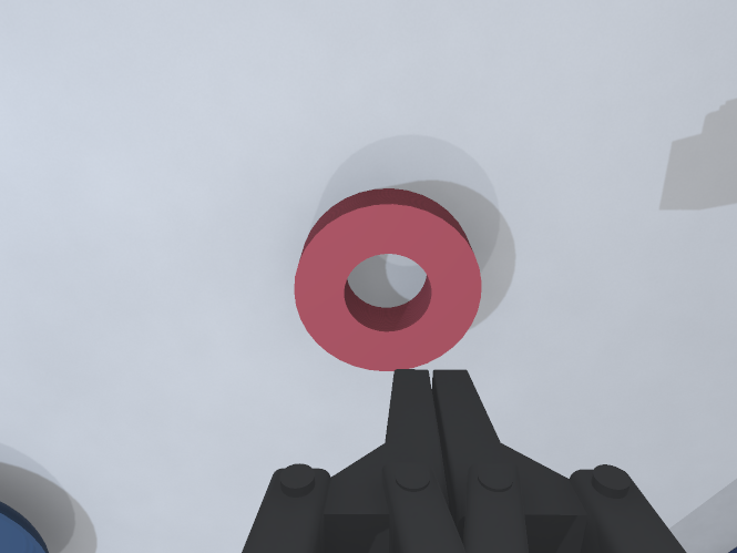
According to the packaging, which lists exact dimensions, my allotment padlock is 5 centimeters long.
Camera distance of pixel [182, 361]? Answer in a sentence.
It's roughly 23.2 centimeters from the lens.
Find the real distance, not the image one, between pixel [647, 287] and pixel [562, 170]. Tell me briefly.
Roughly 6.3 centimeters in a straight line.
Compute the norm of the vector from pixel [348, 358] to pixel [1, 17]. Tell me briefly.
About 16.3 centimeters, straight-line.
